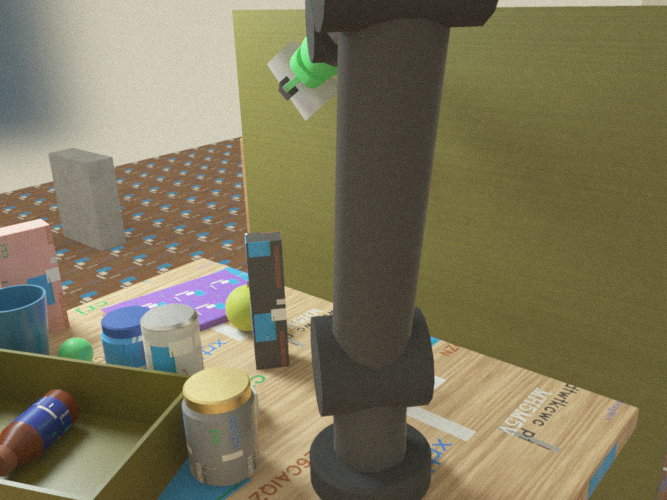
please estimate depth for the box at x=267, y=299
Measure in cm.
Roughly 85 centimeters

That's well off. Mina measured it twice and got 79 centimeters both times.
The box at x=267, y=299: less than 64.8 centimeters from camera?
No

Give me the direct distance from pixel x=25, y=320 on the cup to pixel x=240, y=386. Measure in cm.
Roughly 33 centimeters

